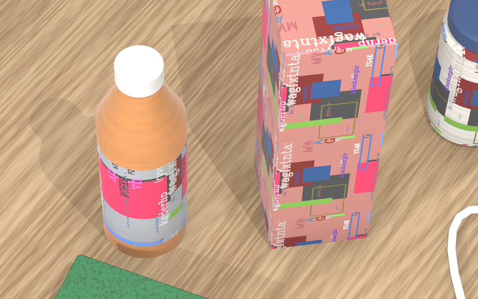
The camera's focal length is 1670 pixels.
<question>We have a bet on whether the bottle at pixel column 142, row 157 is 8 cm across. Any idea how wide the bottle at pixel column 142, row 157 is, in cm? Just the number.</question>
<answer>5.6</answer>
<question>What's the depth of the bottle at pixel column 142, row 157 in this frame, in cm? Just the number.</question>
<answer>103.2</answer>
